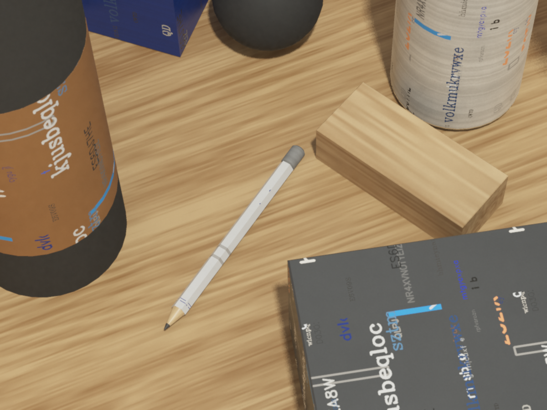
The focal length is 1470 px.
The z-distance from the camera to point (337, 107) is 74.3 cm.
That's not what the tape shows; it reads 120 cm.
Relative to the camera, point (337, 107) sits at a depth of 120 cm.
